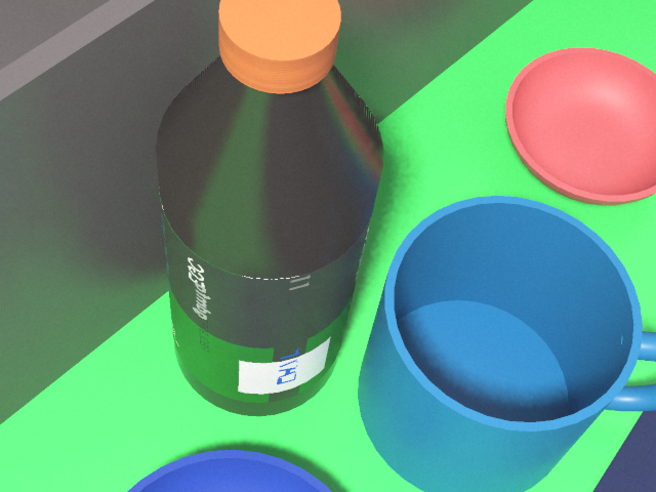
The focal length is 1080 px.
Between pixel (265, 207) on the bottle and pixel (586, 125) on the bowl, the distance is 24.7 centimeters.
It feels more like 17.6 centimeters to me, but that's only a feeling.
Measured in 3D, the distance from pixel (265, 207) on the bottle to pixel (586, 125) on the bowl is 24.7 centimeters.
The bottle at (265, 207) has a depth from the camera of 29.3 centimeters.
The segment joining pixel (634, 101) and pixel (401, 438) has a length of 20.9 centimeters.
